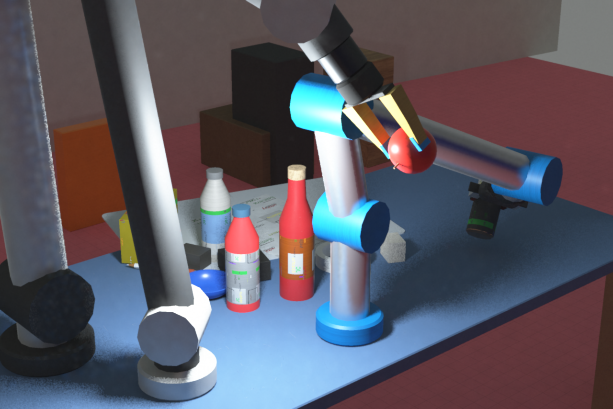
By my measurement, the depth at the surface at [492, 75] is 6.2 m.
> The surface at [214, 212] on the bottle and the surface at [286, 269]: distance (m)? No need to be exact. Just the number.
0.2
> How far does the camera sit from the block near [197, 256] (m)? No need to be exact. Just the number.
1.8
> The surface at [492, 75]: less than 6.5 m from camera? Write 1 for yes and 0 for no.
1
